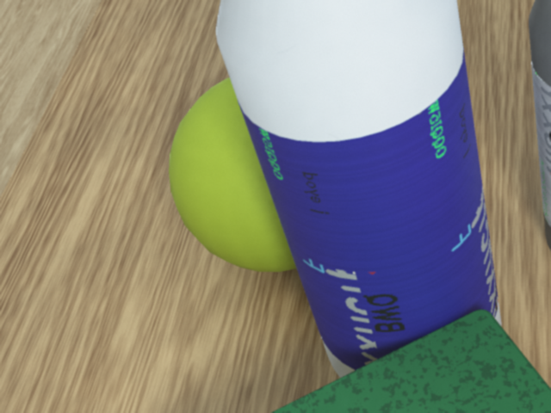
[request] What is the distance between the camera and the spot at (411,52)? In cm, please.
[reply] 23.2 cm.
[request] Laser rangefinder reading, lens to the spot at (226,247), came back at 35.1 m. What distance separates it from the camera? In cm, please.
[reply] Roughly 35.1 cm. The 35.1 m figure must have the wrong number or unit.
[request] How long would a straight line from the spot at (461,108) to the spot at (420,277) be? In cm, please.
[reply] 5.3 cm.
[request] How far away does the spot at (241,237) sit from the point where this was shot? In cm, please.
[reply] 34.3 cm.
